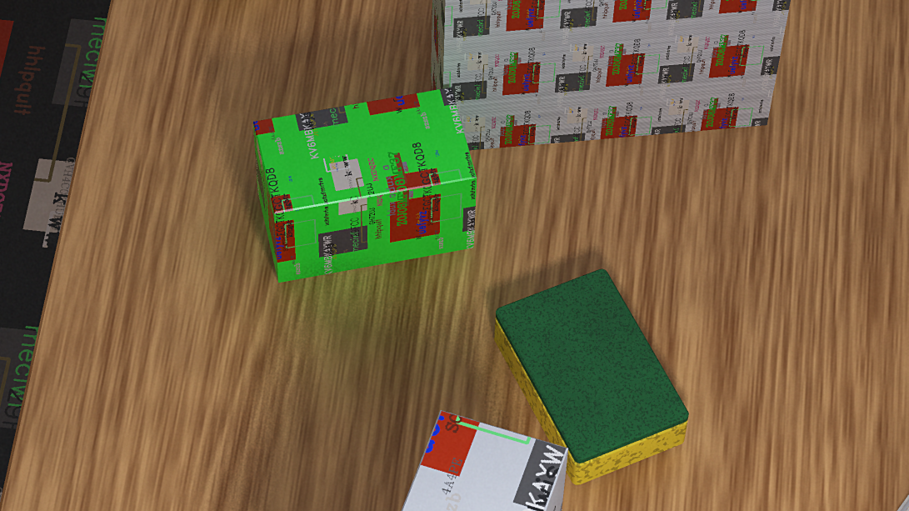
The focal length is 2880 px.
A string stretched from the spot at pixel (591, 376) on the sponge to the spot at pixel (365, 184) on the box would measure 17 centimeters.
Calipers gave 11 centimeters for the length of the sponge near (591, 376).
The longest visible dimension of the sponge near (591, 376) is 11 centimeters.
